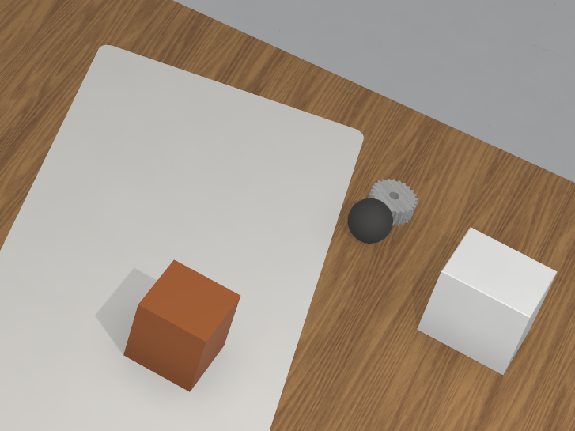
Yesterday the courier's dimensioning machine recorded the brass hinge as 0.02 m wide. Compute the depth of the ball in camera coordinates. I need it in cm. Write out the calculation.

Real size ≈ 3.8 cm
Edge pixels: (348, 221), (392, 221)
Apparent size = 392 - 348 = 44 px
Focal length ≈ 2220 px
Distance from the camera = focal length · real size / apparent size = 2220 · 3.8 / 44 = 191.7 cm
